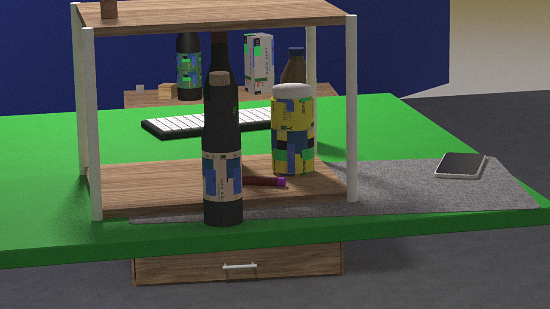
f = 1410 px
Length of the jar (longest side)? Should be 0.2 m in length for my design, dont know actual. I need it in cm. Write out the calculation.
Depth ≈ 234.3 cm
Endpoints: (291, 83), (293, 176)
Apparent size = √((293 - 291)² + (176 - 83)²) = 93 px
Real size = depth · apparent size / focal length = 234.3 · 93 / 1410 = 15.5 cm
